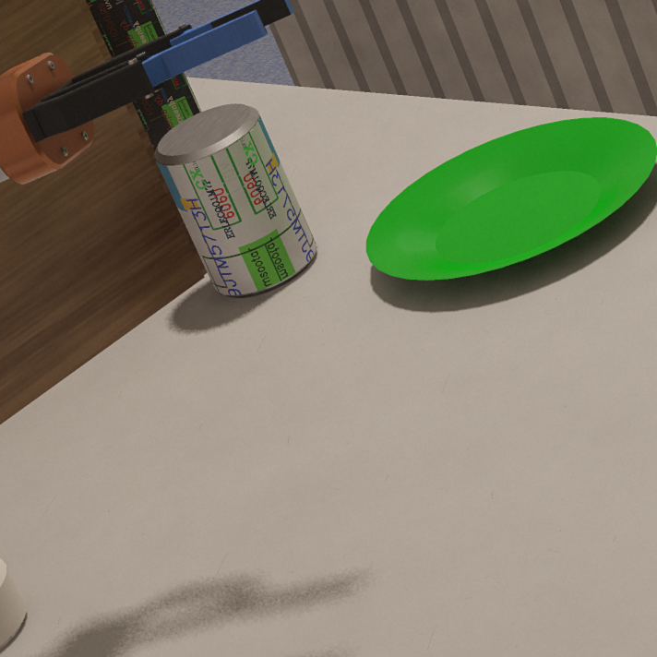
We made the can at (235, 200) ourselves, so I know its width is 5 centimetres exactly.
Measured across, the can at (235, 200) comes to 5 centimetres.
